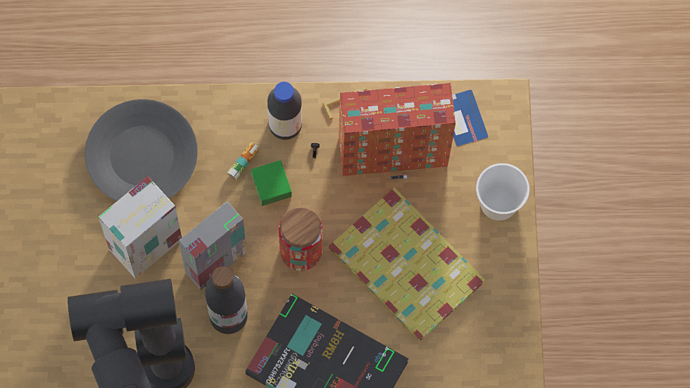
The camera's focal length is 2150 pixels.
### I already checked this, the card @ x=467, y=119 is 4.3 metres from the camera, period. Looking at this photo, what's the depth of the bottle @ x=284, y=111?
Approximately 4.14 metres

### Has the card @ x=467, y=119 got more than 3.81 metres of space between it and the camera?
Yes

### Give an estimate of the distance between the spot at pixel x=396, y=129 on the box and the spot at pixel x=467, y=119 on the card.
Approximately 0.32 metres

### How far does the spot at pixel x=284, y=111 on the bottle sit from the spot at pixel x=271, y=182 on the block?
Approximately 0.16 metres

